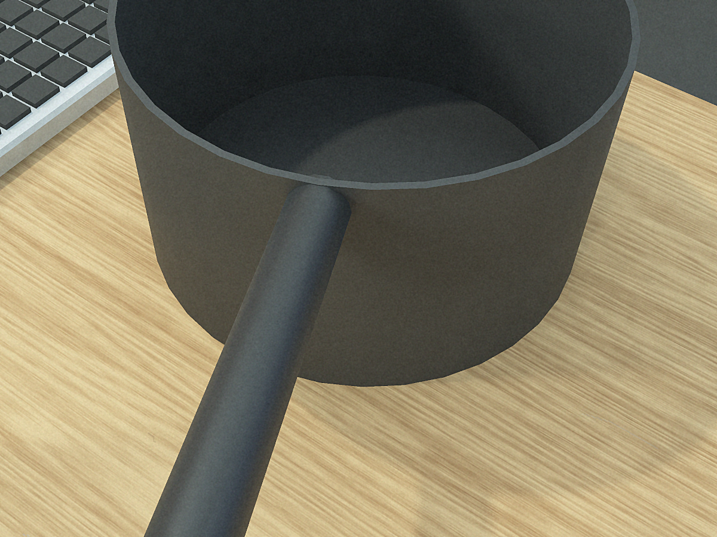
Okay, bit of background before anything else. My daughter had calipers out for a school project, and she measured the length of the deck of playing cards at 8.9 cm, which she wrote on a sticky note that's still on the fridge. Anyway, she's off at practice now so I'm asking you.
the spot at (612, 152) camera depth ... 52.2 cm.
